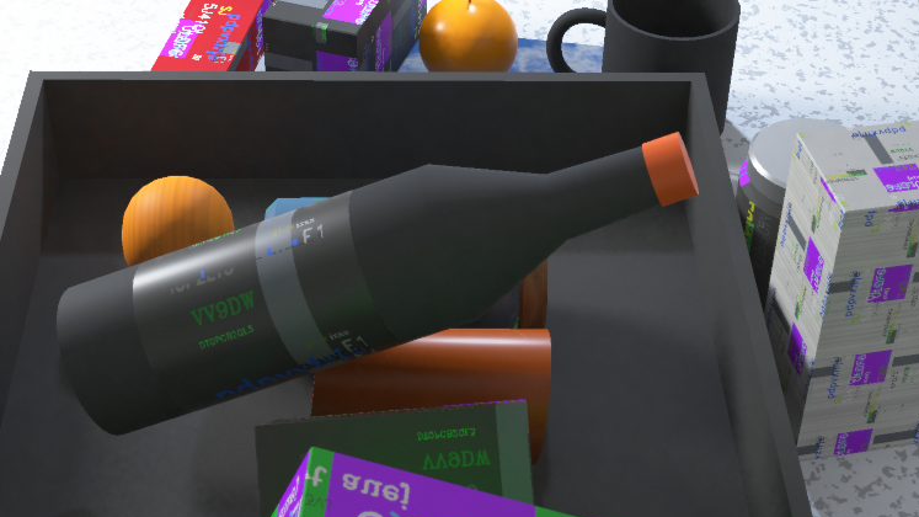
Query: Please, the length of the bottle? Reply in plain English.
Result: About 30.4cm.
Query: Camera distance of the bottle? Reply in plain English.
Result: Approximately 78.9cm.
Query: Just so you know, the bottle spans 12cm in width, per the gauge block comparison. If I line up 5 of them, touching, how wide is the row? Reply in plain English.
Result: It works out to 60cm.
